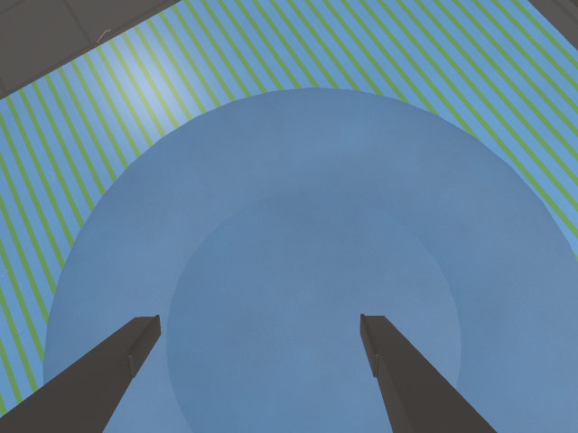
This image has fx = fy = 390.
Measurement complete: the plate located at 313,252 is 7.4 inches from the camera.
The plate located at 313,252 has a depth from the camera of 7.4 inches.
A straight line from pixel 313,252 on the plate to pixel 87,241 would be 4.2 inches long.
